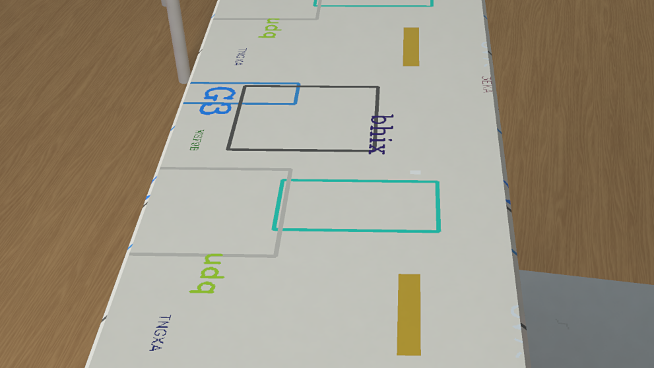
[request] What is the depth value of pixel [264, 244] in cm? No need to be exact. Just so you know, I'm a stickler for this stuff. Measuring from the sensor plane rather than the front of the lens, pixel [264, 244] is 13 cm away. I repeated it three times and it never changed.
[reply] 13 cm.
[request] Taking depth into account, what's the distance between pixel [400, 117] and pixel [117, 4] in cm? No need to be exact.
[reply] ~237 cm.
